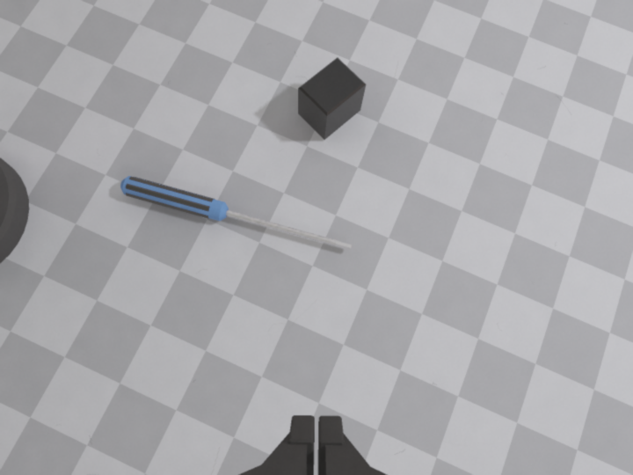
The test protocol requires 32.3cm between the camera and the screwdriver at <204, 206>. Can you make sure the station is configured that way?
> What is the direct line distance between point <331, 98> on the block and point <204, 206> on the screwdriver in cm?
approx 10.4cm
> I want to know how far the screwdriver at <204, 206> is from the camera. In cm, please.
Its depth is about 34.2cm.
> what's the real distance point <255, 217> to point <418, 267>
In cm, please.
My estimate is 10.9cm.
